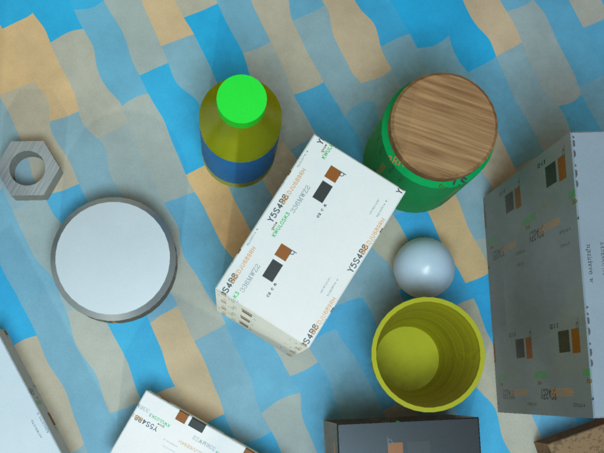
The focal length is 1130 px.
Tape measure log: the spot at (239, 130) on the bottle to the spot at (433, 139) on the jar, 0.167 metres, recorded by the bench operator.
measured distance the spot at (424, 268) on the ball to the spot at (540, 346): 0.155 metres
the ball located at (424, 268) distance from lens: 1.073 metres
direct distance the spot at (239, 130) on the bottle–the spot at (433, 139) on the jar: 0.167 metres
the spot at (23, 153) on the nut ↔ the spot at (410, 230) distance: 0.389 metres
